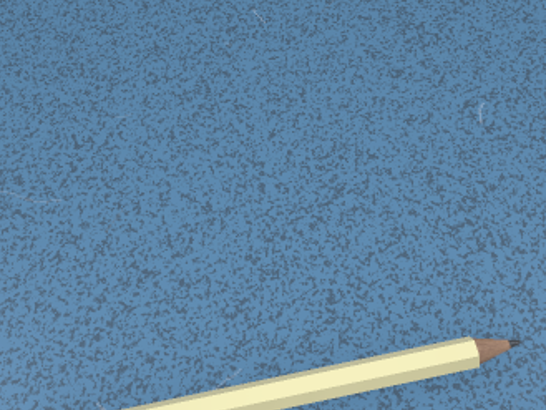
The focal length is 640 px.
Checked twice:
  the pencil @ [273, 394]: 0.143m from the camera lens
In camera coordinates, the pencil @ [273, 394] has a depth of 0.143m.
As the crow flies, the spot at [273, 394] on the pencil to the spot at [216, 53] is 0.105m.
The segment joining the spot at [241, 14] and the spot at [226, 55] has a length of 0.017m.
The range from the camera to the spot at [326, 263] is 0.162m.
